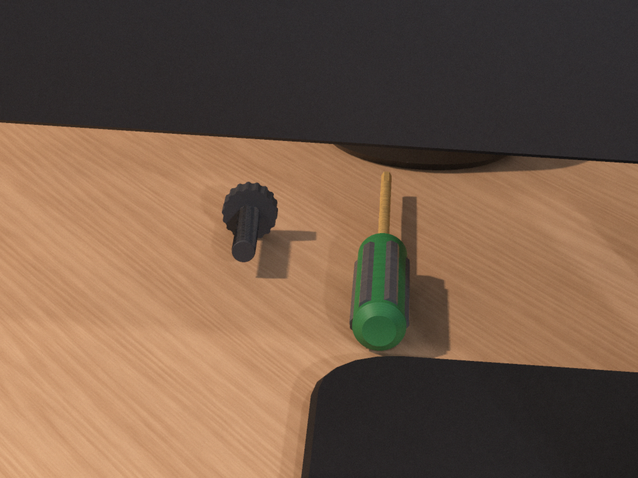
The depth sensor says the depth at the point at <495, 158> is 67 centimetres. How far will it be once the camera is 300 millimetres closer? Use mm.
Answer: 370
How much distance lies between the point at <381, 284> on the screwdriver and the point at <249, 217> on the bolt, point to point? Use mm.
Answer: 73
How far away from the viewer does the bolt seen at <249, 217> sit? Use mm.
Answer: 575
